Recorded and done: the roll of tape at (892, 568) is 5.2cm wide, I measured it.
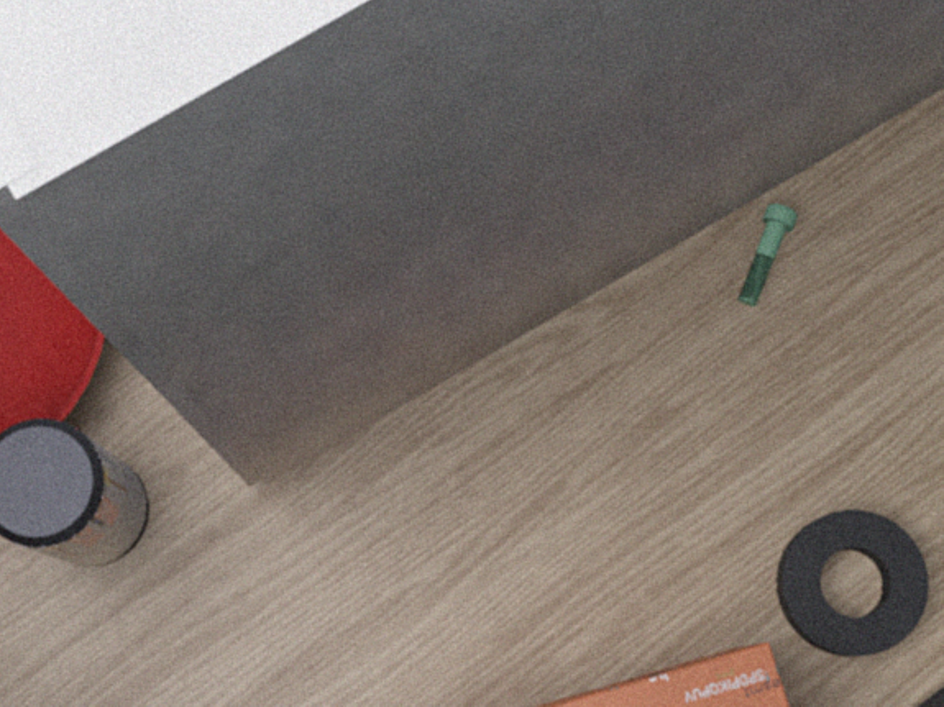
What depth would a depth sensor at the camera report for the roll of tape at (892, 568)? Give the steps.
Actual size ≈ 5.2 cm (given)
Edge pixels: (777, 583), (928, 583)
Size in the image = 928 - 777 = 151 px
Focal length ≈ 2000 px
Distance = focal length · actual size / size in the image = 2000 · 5.2 / 151 = 68.9 cm
